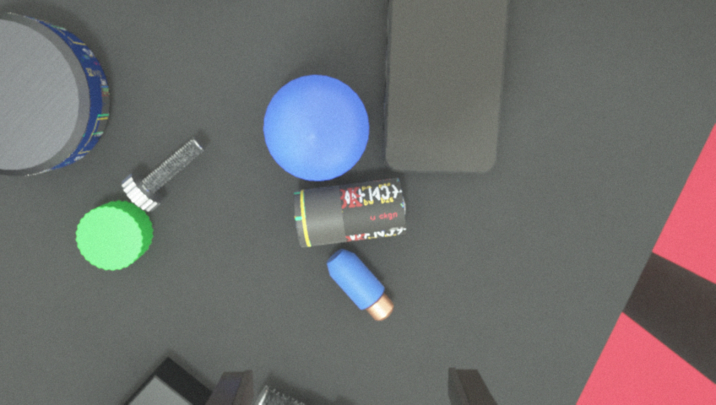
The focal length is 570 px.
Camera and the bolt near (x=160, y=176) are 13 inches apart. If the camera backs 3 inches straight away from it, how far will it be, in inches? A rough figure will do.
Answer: 16
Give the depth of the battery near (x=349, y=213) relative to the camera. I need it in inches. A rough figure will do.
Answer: 13
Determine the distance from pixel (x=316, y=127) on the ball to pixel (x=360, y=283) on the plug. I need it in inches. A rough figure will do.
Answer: 4
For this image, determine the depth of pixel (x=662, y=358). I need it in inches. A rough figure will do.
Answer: 56
